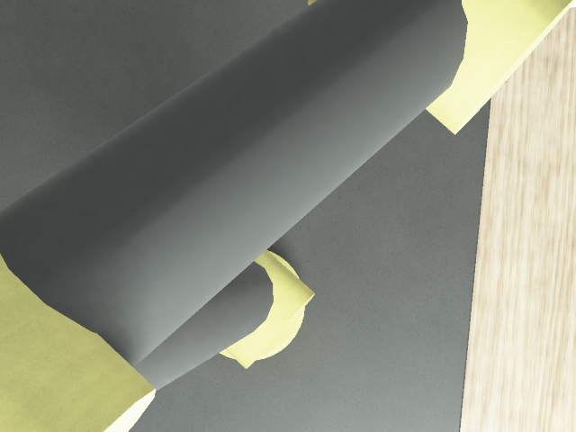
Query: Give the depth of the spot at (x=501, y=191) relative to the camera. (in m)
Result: About 1.838 metres.
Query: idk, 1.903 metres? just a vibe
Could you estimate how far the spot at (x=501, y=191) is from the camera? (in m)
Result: Looks like 1.838 metres.
